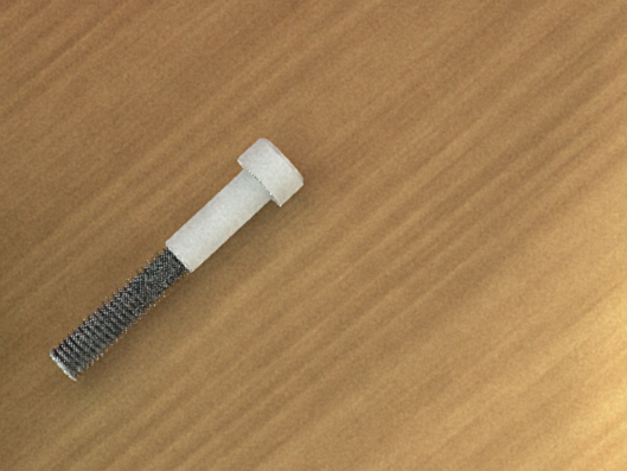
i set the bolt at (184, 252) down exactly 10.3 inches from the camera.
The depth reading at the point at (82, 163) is 11.3 inches.
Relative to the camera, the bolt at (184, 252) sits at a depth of 10.3 inches.
